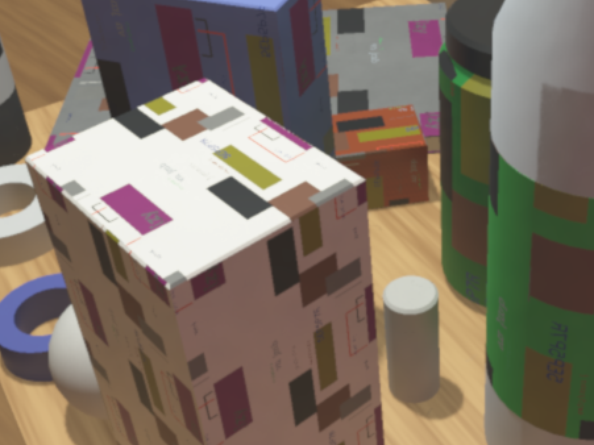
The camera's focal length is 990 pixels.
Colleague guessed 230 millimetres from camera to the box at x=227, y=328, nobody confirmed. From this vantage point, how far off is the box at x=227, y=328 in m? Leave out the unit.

0.28

